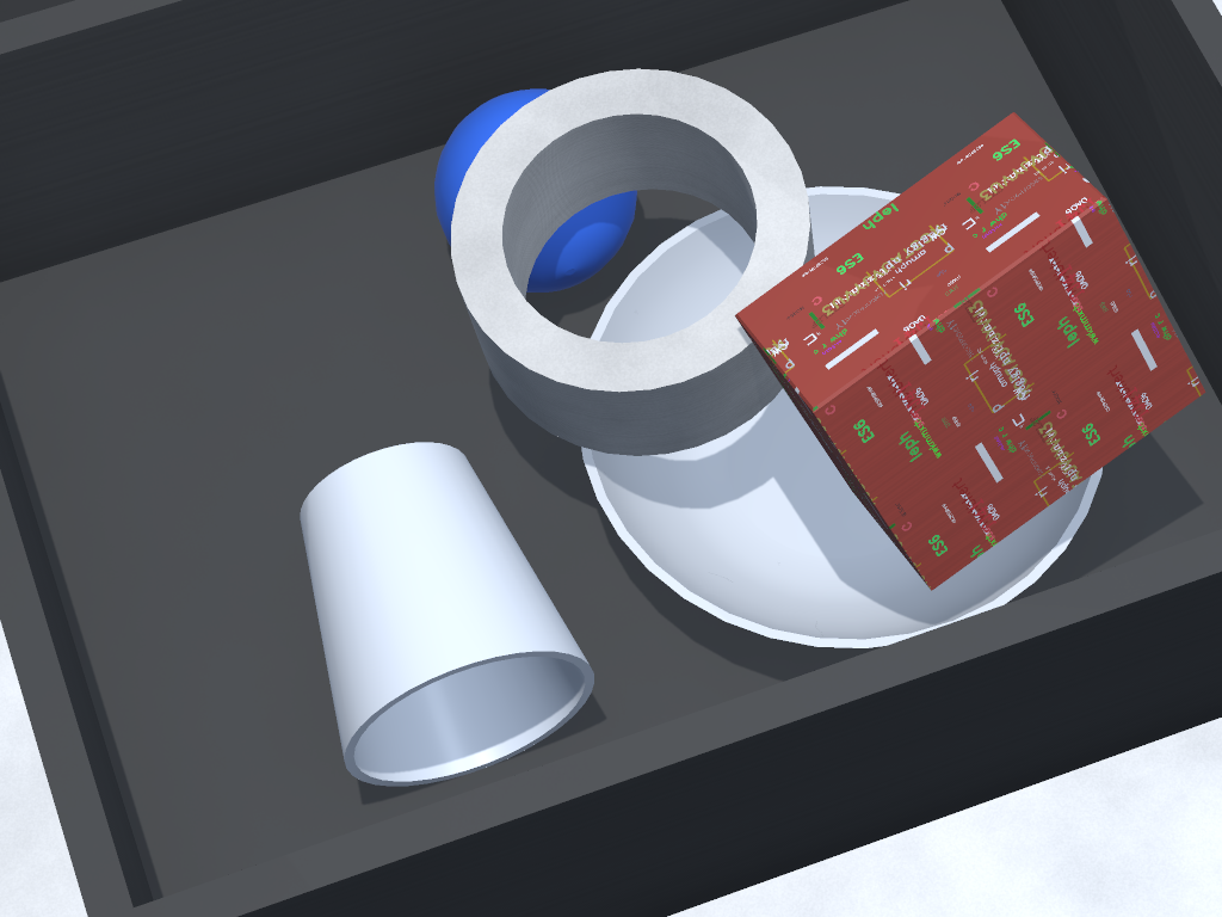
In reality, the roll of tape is 10.4 cm wide.
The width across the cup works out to 6.7 cm.
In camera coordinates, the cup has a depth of 81.7 cm.
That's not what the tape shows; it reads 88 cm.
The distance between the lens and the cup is 88 cm.
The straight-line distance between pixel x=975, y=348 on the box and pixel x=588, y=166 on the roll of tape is 16.7 cm.
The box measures 10.9 cm across.
